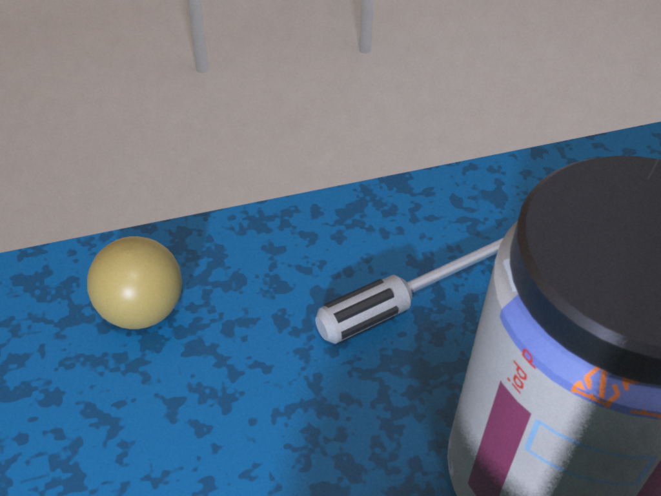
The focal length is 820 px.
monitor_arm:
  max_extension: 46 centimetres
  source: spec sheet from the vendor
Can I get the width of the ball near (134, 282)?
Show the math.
Depth ≈ 34.3 cm
Opposite edges: (87, 282), (181, 282)
Apparent size = 181 - 87 = 94 px
True size = depth · apparent size / focal length = 34.3 · 94 / 820 = 3.9 cm
